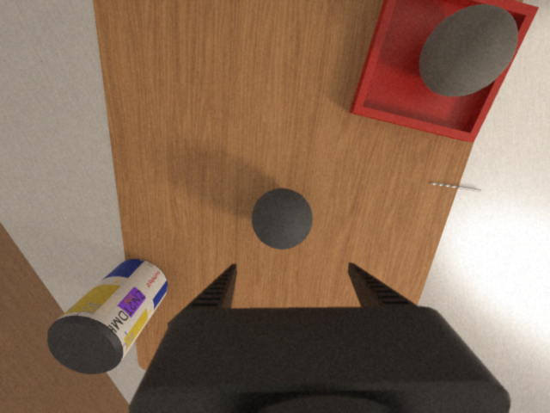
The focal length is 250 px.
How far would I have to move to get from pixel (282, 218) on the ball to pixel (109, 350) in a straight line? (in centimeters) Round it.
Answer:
21
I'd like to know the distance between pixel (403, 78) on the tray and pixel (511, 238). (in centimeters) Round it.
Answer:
24
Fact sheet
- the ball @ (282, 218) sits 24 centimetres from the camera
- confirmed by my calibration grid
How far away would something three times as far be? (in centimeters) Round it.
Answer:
72
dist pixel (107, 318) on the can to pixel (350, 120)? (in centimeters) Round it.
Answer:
32
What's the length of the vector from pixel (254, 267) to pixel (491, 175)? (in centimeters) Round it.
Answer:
30
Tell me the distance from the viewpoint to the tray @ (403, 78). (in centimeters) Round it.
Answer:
25
